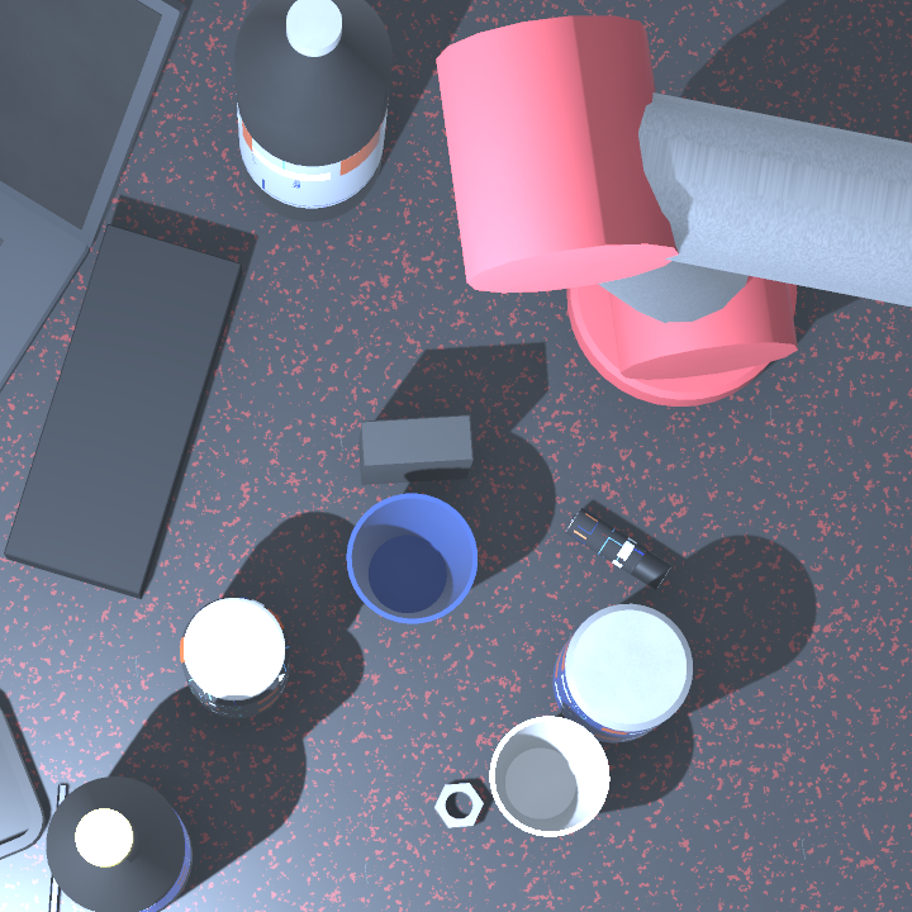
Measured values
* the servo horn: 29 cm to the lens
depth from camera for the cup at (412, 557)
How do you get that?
True size ≈ 7.6 cm
Endpoints: (347, 558), (476, 558)
Size in pixels = 476 - 347 = 129 px
Focal length ≈ 3660 px
Distance = focal length × true size / size in pixels = 3660 × 7.6 / 129 = 215.6 cm
